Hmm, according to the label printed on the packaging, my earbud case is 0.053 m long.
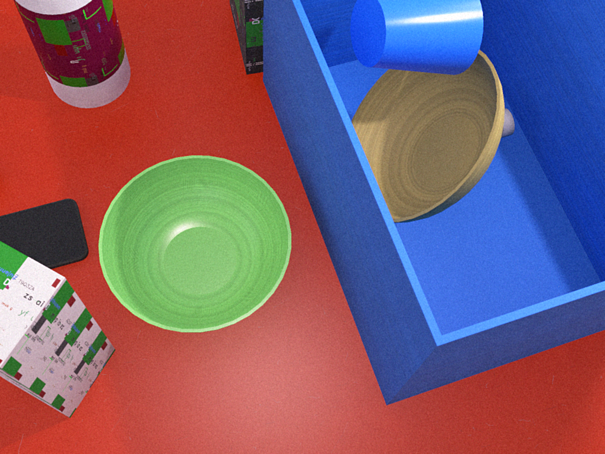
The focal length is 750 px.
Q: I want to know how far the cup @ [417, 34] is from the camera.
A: Roughly 0.609 m
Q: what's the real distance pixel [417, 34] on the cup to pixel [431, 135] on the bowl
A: Roughly 0.136 m
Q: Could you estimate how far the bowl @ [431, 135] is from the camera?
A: Roughly 0.723 m
